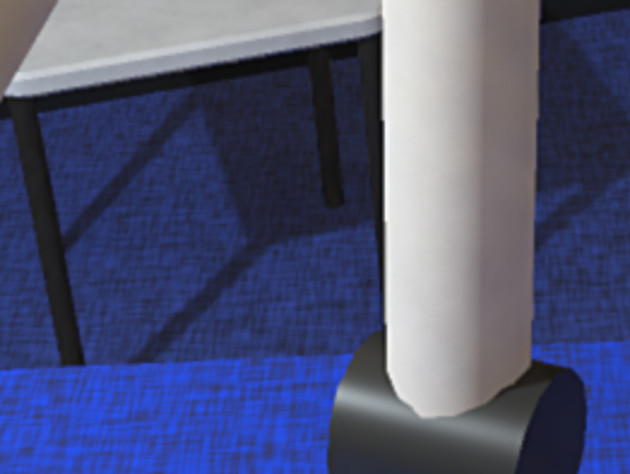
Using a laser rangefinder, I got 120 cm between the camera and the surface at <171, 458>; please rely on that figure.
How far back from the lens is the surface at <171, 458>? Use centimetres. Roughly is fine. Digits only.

120

